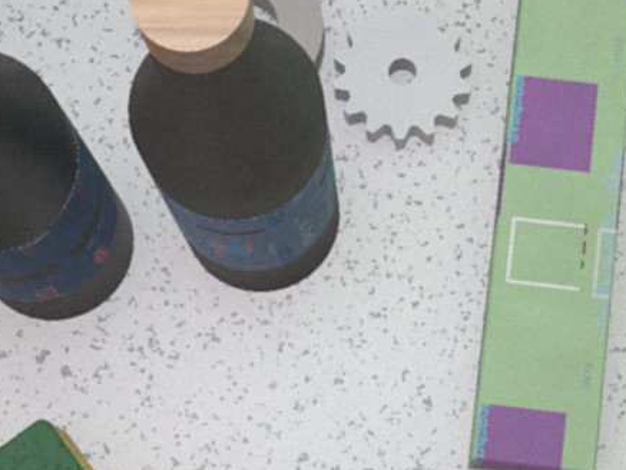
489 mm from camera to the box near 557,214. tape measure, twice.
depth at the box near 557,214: 489 mm
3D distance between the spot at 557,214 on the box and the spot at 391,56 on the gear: 76 mm
